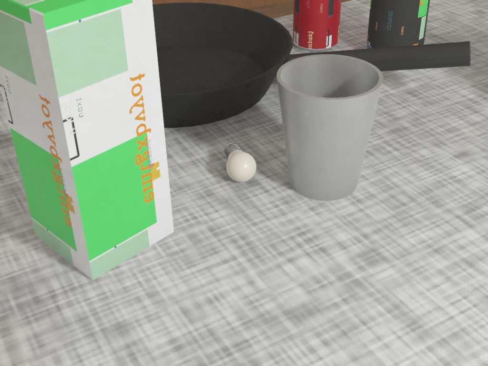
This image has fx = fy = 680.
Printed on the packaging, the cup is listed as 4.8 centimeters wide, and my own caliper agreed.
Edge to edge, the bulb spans 1.6 centimeters.
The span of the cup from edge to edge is 4.8 centimeters.
